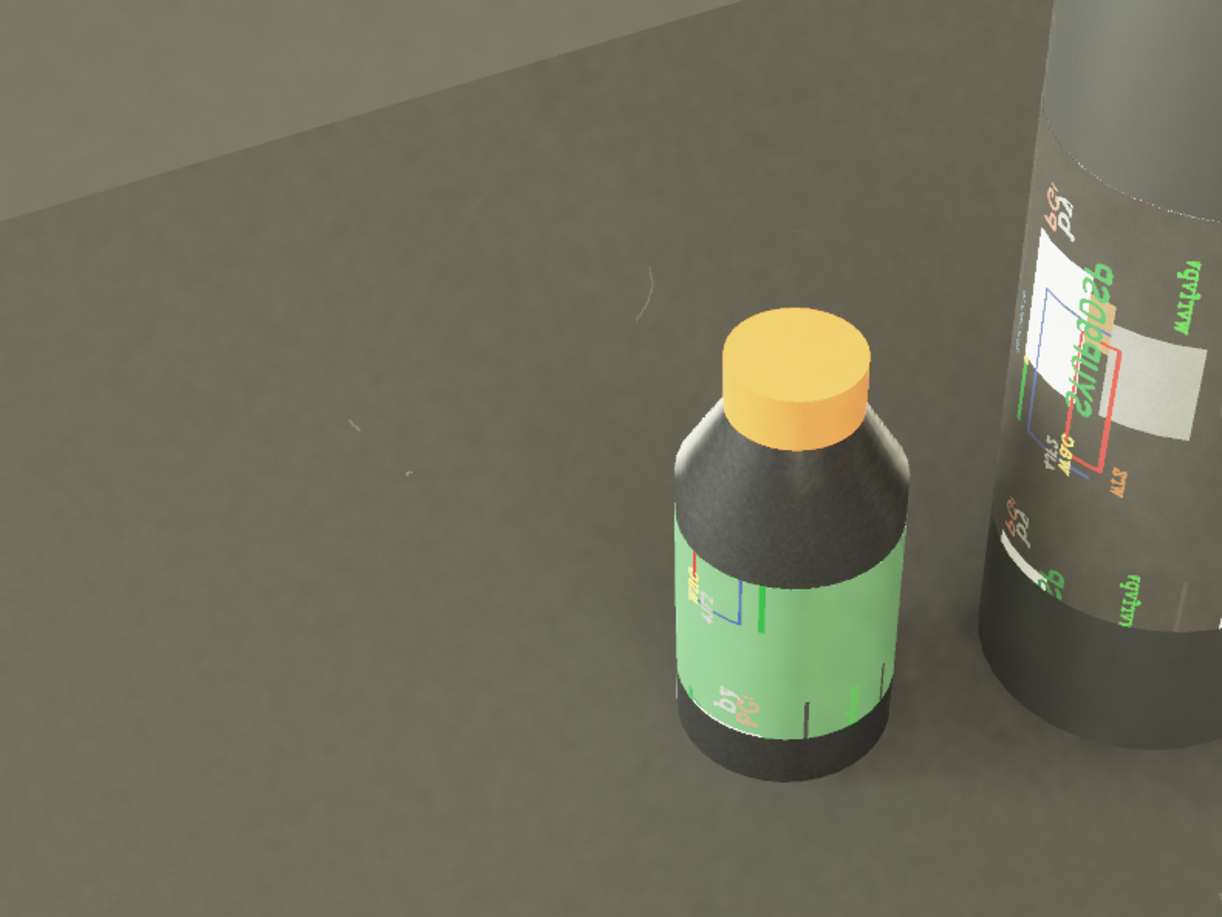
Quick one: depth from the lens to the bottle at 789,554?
47.2 cm.
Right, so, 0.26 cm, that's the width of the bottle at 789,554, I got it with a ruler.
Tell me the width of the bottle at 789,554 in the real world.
I think there's been a mix-up: it looks like 4.9 cm, not 0.26 cm.
